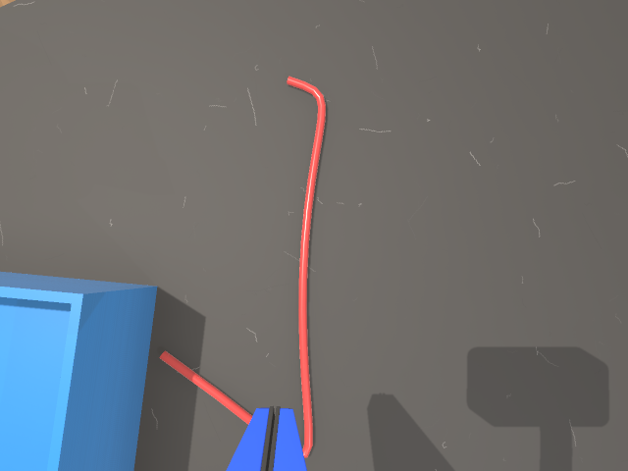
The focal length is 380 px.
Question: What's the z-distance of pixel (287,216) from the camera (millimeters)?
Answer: about 246 millimetres

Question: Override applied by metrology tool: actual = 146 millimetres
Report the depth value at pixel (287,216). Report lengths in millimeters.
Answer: 146 millimetres

